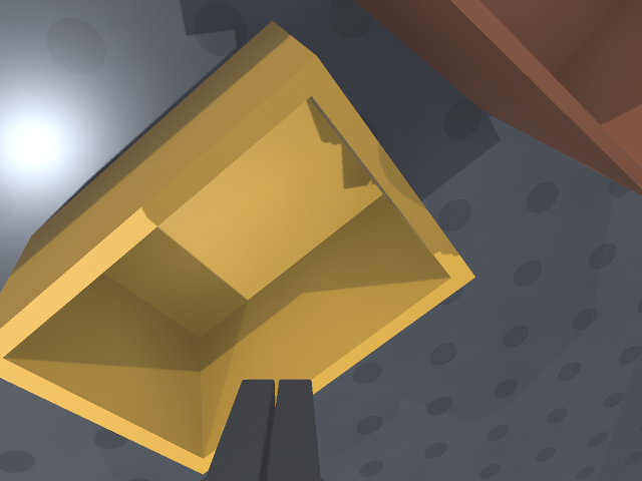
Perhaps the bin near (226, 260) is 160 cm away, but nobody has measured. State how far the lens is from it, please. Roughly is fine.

roughly 19 cm

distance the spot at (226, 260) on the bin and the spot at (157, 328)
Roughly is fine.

roughly 4 cm

